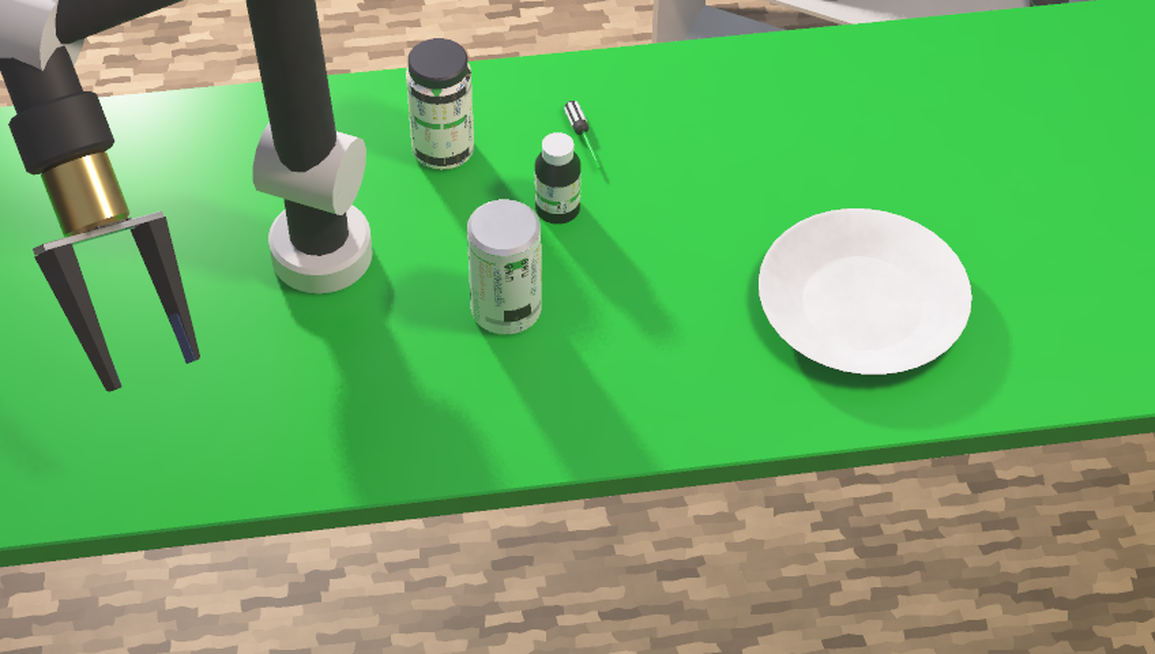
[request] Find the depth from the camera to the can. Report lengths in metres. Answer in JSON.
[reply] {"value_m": 1.91}
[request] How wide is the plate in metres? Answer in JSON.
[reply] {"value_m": 0.2}
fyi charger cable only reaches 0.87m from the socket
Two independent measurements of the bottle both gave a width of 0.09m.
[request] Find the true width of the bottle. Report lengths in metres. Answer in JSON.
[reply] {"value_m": 0.09}
